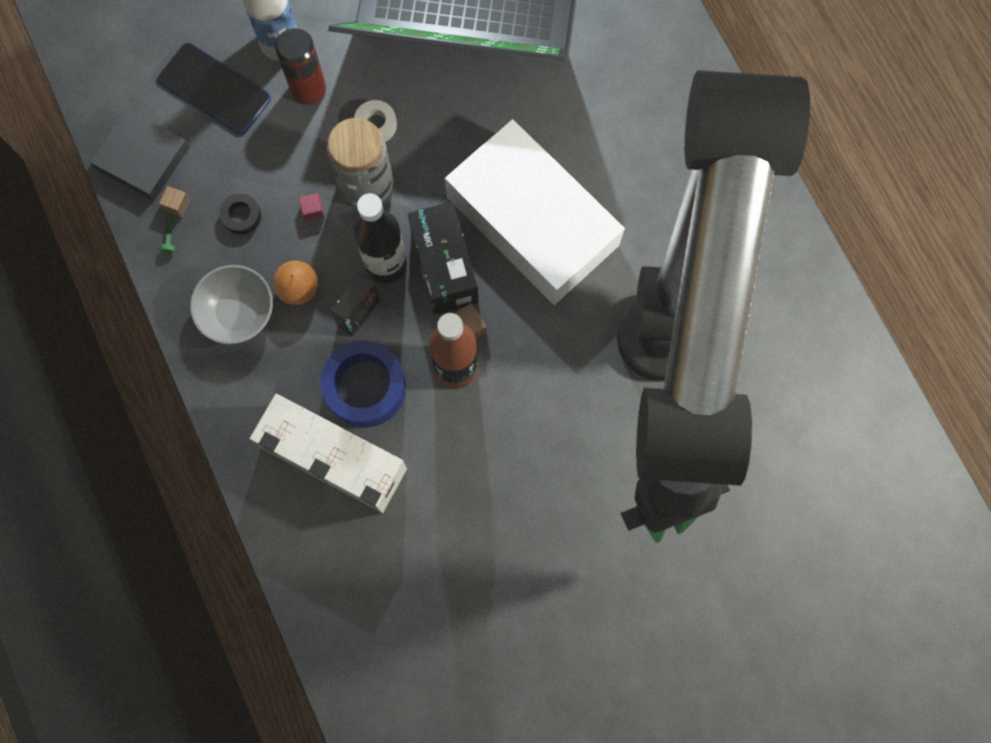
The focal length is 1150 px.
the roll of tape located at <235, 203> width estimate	0.05 metres
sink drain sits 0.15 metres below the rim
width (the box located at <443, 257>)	0.07 metres
